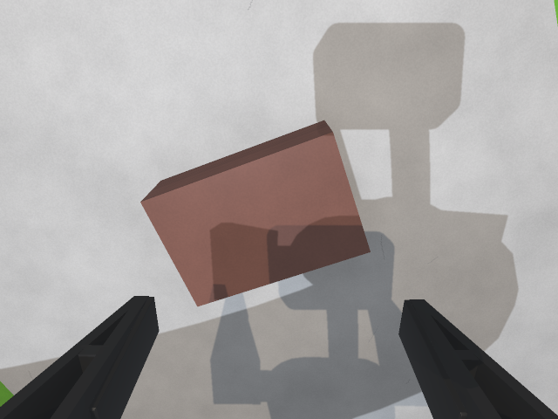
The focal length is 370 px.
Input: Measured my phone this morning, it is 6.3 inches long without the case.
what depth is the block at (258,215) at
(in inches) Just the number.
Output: 6.2
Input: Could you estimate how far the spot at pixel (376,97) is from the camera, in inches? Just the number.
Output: 6.6
